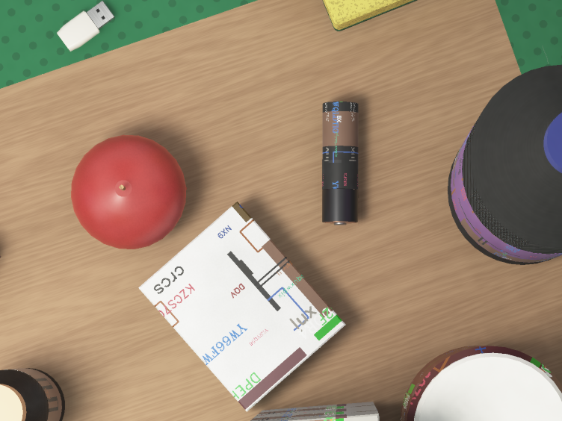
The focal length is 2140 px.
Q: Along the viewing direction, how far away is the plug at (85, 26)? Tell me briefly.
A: Along the camera's viewing axis, the plug at (85, 26) is 1259 mm out.
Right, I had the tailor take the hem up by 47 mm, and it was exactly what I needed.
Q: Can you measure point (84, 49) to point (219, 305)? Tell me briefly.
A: The straight-line distance between point (84, 49) and point (219, 305) is 175 mm.
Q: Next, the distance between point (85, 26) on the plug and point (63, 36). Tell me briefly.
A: The direct distance between point (85, 26) on the plug and point (63, 36) works out to 14 mm.
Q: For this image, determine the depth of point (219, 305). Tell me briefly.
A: Seen from the camera, point (219, 305) lies at a depth of 1225 mm.
